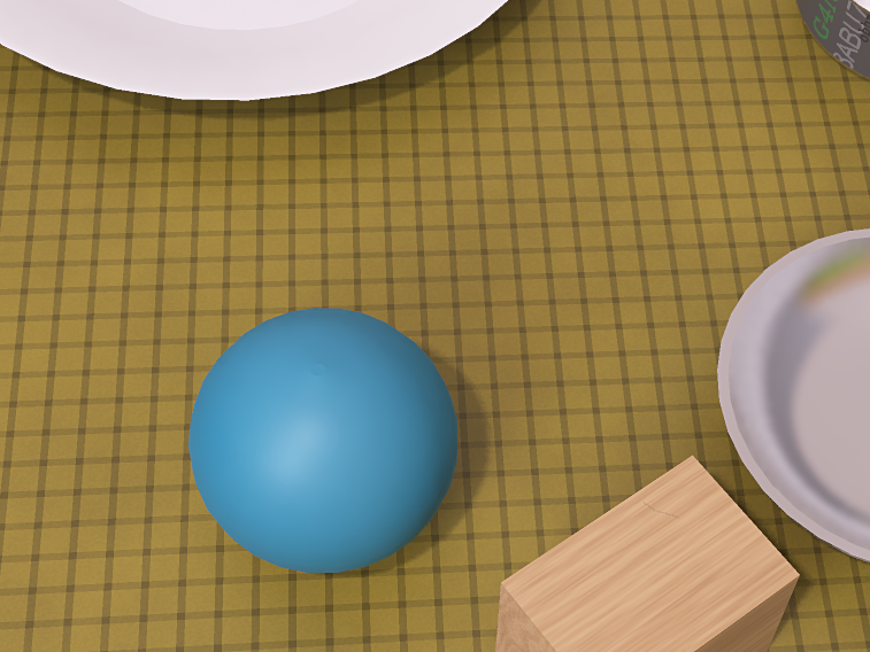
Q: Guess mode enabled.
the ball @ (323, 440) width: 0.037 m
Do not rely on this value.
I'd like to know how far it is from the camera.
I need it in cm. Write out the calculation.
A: True size ≈ 6.4 cm
Opposite edges: (189, 440), (456, 440)
Apparent size = 456 - 189 = 267 px
Focal length ≈ 1690 px
Distance = focal length × true size / apparent size = 1690 × 6.4 / 267 = 40.5 cm
